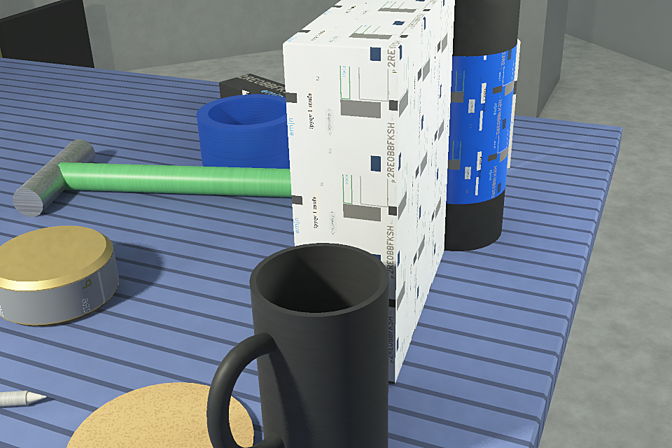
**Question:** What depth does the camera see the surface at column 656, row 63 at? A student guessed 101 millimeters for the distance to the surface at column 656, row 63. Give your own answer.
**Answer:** Approximately 3310 millimeters

